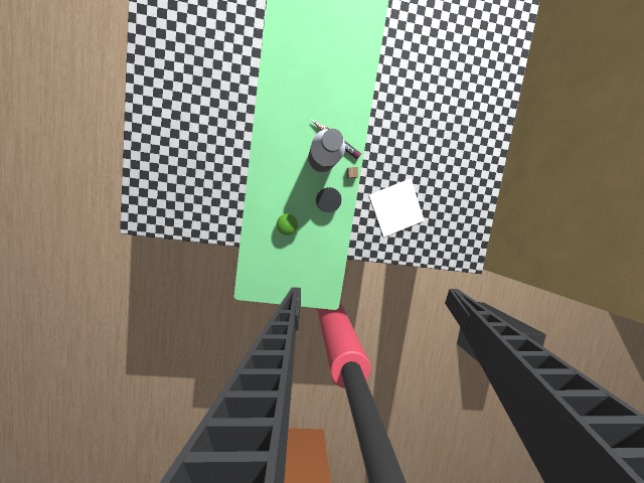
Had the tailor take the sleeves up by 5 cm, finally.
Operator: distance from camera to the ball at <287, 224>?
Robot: 49.4 cm
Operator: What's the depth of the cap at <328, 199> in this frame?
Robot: 50.8 cm
